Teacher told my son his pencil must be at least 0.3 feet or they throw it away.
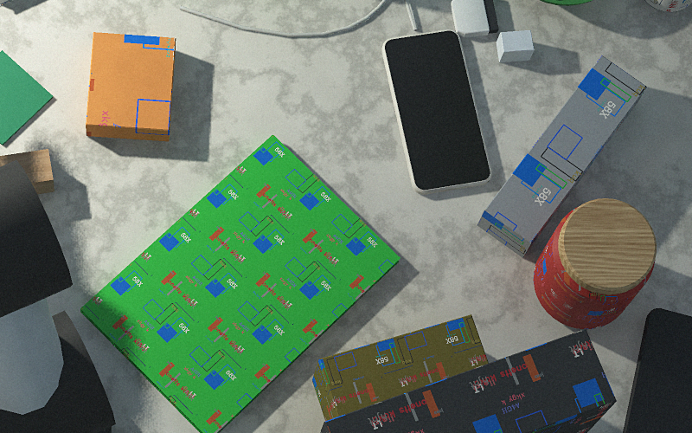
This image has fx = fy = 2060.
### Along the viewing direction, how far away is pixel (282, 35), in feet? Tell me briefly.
5.9 feet, roughly.

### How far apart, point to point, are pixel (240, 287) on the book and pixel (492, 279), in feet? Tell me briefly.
About 0.7 feet.

